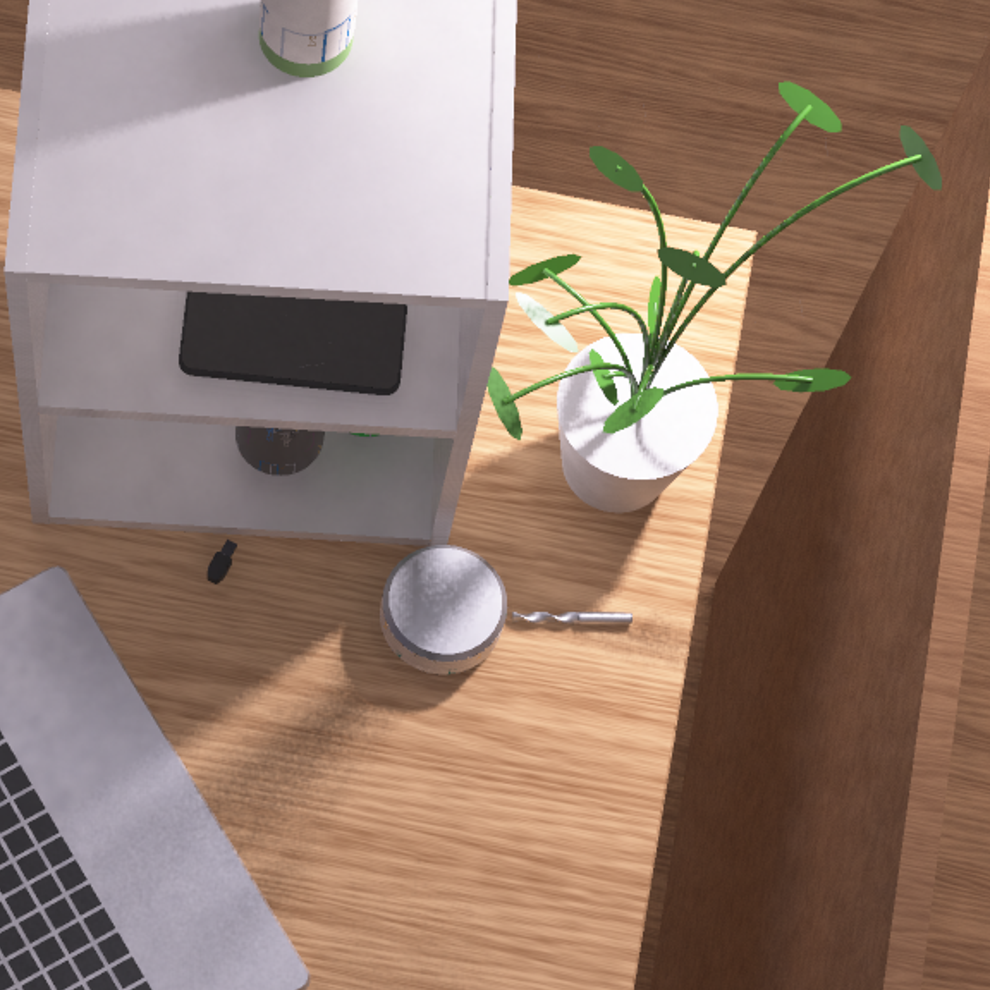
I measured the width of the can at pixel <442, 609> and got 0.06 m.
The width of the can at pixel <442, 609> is 0.06 m.
